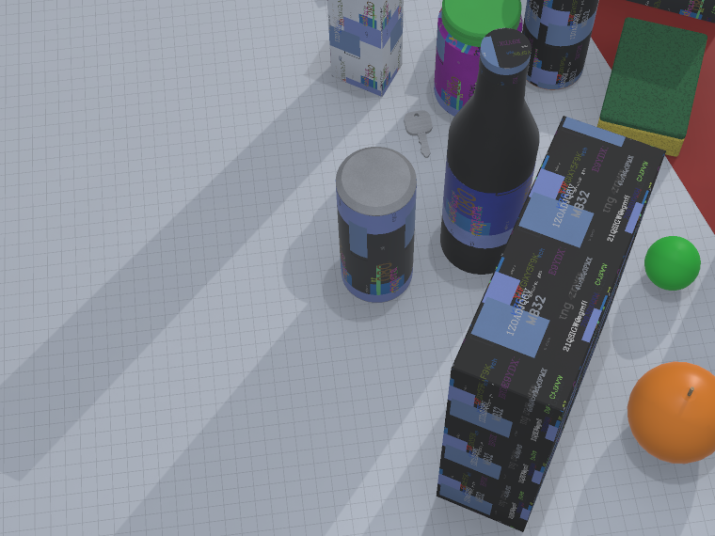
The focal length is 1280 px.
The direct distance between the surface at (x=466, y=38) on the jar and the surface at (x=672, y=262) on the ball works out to 219 mm.
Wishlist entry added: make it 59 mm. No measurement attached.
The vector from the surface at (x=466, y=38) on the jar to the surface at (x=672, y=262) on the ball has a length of 219 mm.
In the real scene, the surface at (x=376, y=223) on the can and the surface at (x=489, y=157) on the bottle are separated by 84 mm, point to point.
